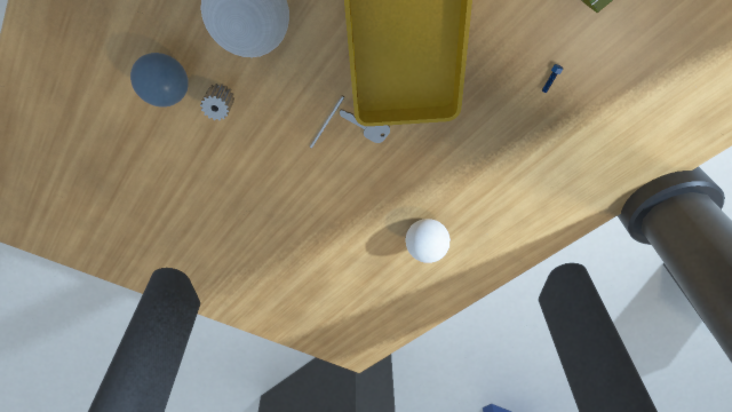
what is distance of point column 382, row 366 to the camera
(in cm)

approx. 185.2 cm

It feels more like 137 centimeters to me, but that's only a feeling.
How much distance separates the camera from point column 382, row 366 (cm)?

approx. 185.2 cm

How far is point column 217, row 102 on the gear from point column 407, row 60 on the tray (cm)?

approx. 15.4 cm

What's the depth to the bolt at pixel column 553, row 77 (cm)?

approx. 33.9 cm

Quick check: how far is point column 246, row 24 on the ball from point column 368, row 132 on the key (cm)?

approx. 14.5 cm

